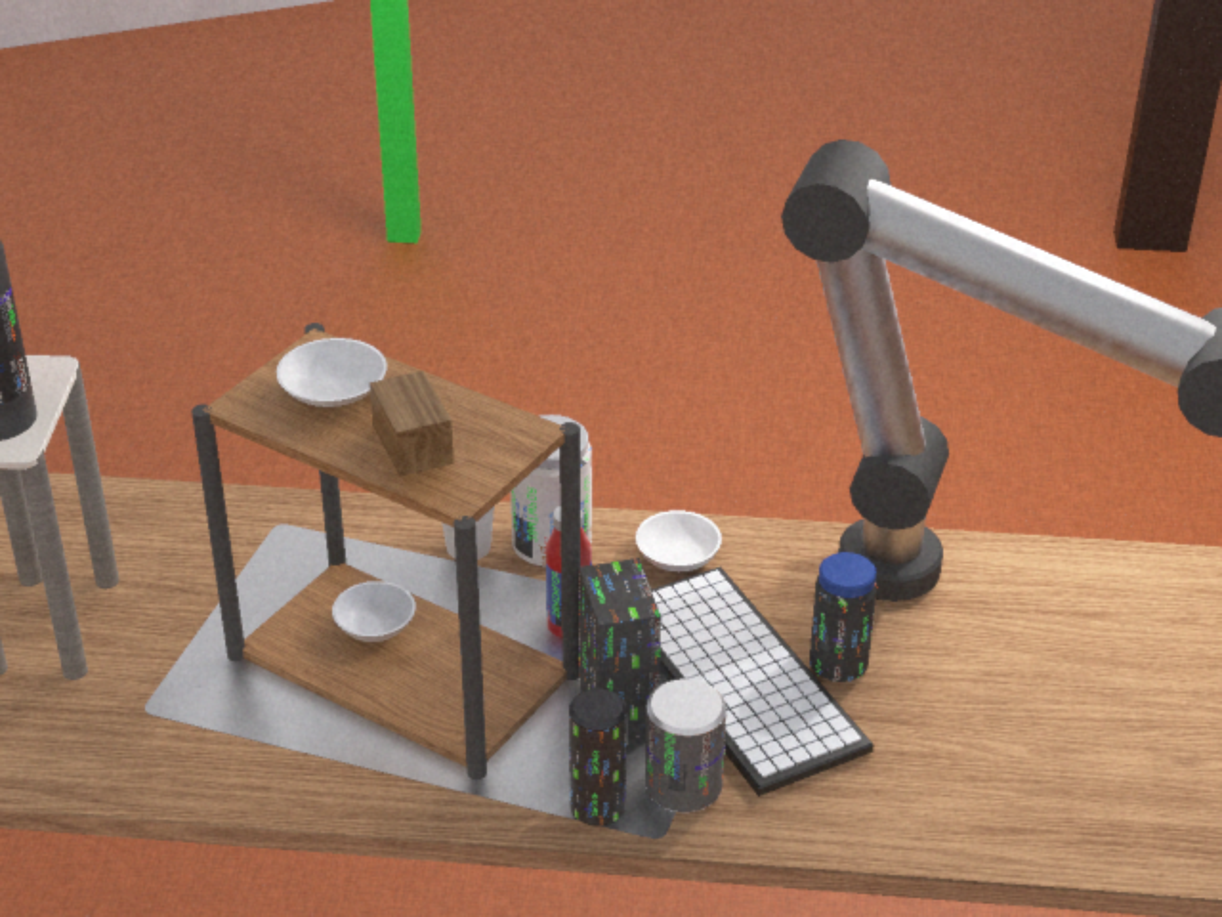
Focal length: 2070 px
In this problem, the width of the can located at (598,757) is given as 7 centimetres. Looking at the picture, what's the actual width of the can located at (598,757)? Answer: 7 centimetres
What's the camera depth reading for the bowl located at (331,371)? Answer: About 274 centimetres
